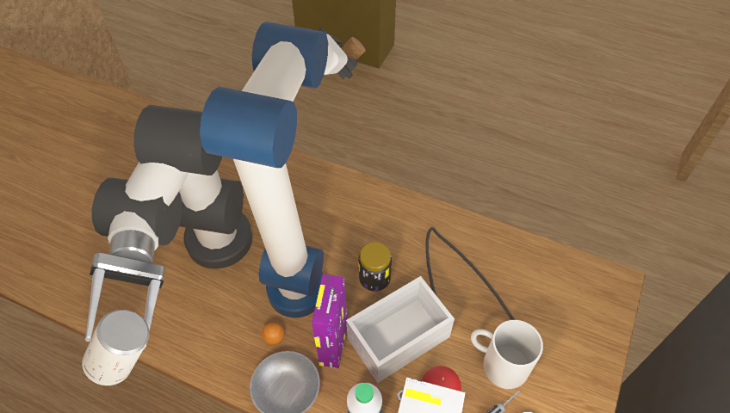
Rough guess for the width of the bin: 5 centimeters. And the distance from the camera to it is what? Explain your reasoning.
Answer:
Real span ≈ 12.6 cm
Edge pixels: (382, 299), (418, 356)
Apparent span = √((418 - 382)² + (356 - 299)²) = 67 px
Focal length ≈ 620 px
Distance = focal length × real span / apparent span = 620 × 12.6 / 67 = 116.6 cm
